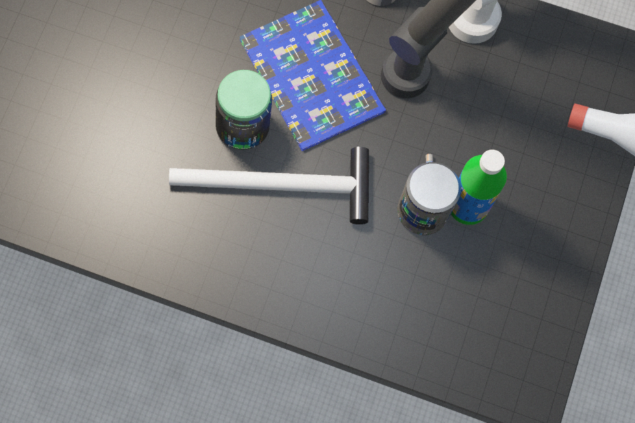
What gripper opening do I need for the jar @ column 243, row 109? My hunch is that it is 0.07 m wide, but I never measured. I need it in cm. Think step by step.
Depth ≈ 192.7 cm
Edges: (215, 109), (271, 109)
Size in pixels = 271 - 215 = 56 px
Focal length ≈ 1370 px
Real size = depth · size in pixels / focal length = 192.7 · 56 / 1370 = 7.9 cm
